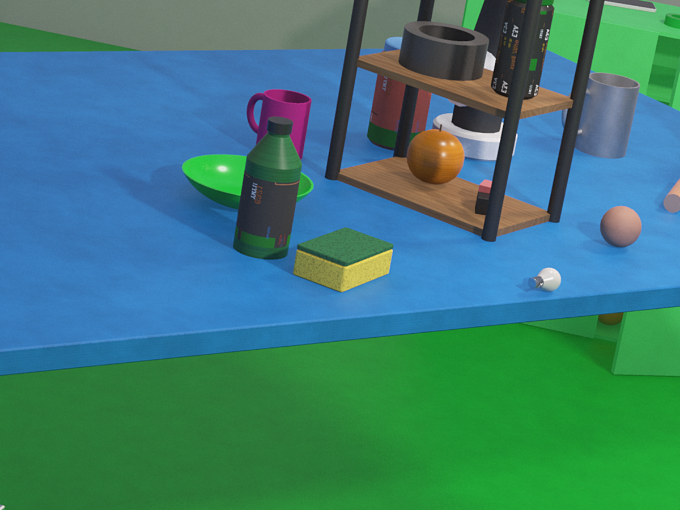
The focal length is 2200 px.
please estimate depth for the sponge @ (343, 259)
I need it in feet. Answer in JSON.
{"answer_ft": 8.3}
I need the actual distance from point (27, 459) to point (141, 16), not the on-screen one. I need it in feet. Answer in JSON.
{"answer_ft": 9.1}
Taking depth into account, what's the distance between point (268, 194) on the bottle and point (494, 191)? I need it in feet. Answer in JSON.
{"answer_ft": 1.1}
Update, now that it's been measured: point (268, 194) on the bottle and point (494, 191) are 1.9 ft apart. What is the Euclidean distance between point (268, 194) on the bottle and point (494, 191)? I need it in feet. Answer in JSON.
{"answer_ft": 1.9}
